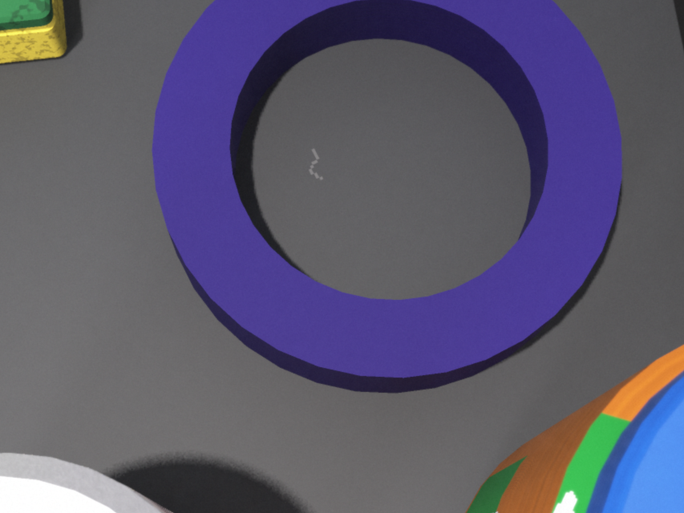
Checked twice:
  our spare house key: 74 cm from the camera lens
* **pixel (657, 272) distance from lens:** 32 cm
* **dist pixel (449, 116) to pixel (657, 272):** 7 cm
